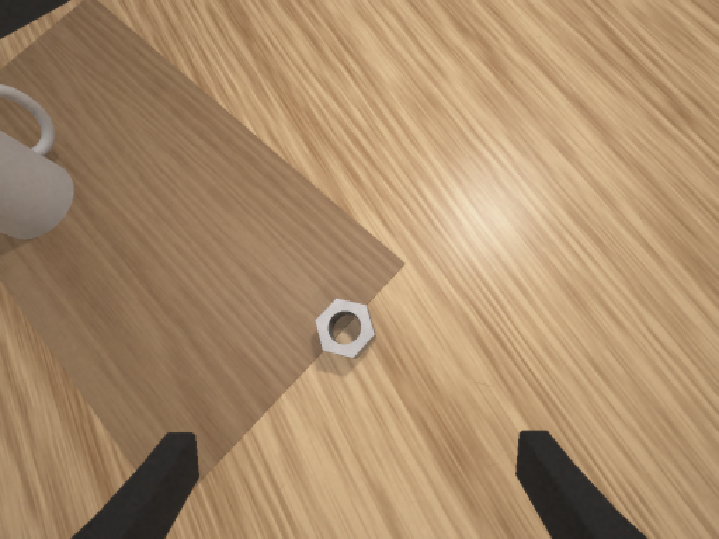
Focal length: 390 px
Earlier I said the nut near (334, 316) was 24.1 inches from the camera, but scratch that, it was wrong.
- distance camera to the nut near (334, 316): 11.2 inches
